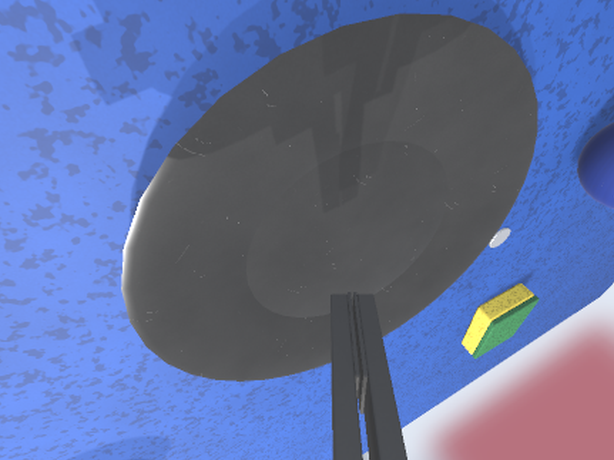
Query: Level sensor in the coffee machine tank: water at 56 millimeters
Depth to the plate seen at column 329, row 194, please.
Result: ~127 millimeters
